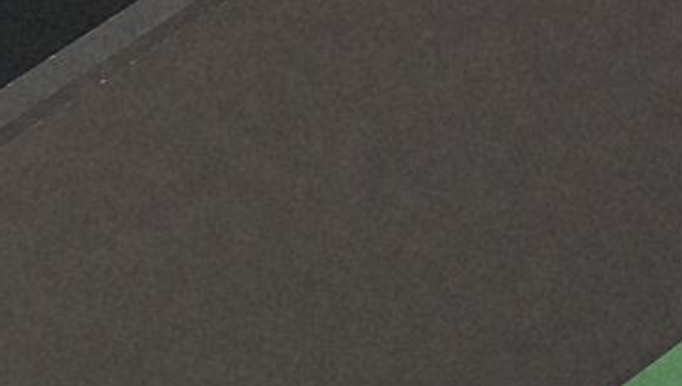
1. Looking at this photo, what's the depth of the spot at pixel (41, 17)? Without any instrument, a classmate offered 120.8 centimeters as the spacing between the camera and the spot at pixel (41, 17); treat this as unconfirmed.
Approx. 180.9 centimeters
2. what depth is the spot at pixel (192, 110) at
Approx. 120.9 centimeters
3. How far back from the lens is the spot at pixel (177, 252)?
Approx. 126.1 centimeters
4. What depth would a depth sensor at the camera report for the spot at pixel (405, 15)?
Approx. 126.1 centimeters
